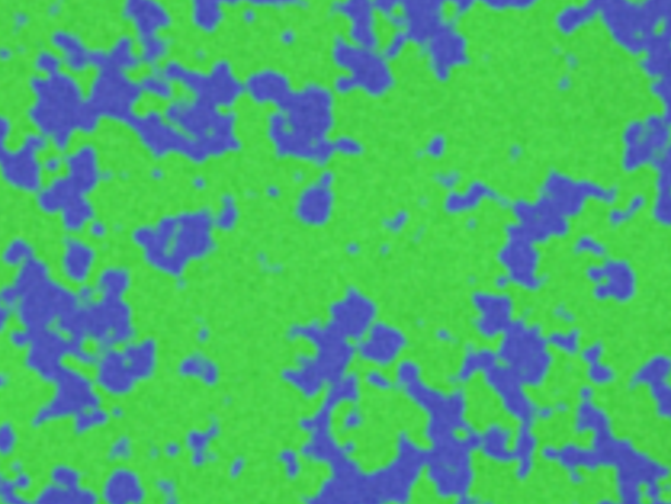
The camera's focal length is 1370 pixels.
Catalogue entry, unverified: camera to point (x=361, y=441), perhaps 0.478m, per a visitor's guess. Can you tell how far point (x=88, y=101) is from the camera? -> Point (x=88, y=101) sits about 0.296m away.
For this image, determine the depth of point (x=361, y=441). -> 0.308m from the camera.
